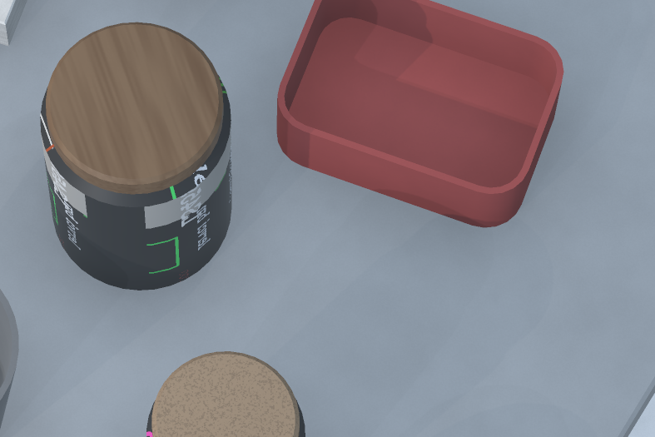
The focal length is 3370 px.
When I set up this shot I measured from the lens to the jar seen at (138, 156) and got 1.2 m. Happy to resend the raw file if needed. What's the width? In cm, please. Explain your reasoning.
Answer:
Distance from the camera ≈ 120.0 cm (given)
Endpoints: (44, 157), (231, 155)
Span in the image = √((231 − 44)² + (157 − 155)²) = 187 px
True span = distance from the camera × span in the image / focal length = 120.0 × 187 / 3370 = 6.7 cm
